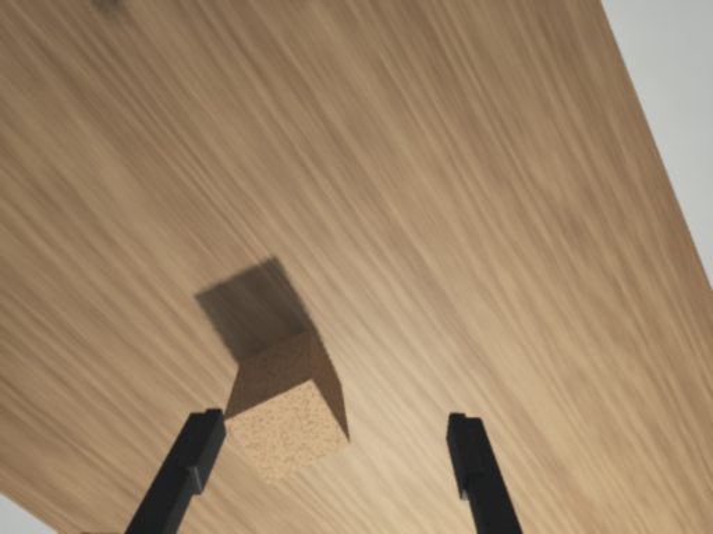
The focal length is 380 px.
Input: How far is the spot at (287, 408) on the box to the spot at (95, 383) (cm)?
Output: 18.8
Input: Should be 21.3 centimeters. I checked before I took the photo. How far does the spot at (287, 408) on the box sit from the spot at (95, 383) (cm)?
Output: 21.3
